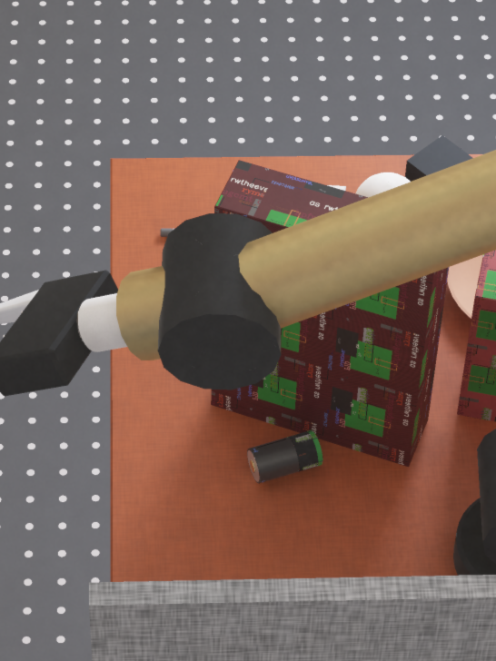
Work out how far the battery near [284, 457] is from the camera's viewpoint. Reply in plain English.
The battery near [284, 457] sits about 6.9 feet away.
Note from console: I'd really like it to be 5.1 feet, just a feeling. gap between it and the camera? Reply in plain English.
Depth: 6.9 feet.
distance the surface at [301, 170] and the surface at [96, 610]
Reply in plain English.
~2.4 feet
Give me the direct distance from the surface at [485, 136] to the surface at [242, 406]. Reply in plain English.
I get 5 feet.
